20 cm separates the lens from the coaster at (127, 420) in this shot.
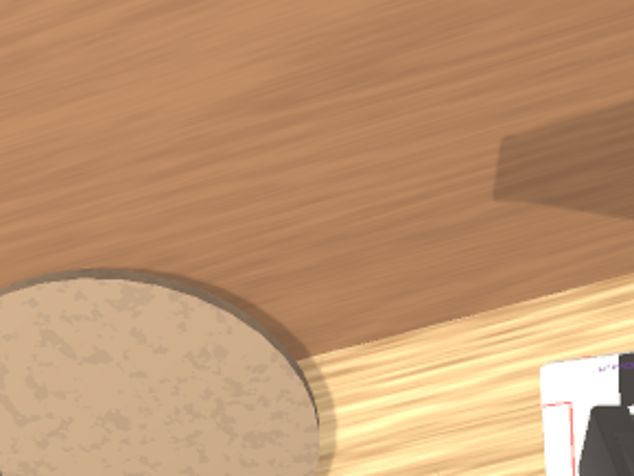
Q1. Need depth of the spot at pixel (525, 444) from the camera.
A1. 20.9 cm

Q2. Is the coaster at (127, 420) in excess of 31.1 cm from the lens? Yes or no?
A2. No

